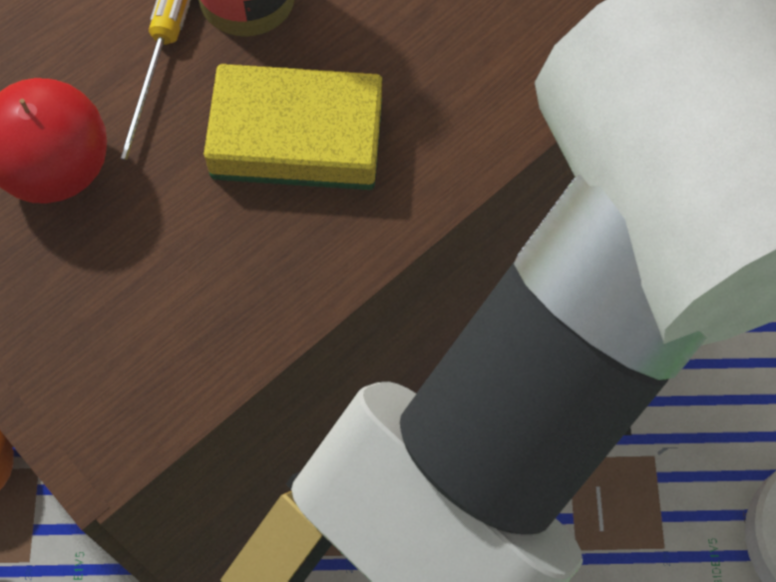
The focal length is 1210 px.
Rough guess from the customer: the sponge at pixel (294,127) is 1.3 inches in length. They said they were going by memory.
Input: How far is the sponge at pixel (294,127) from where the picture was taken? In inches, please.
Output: around 25.8 inches
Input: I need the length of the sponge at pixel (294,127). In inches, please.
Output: around 3.6 inches
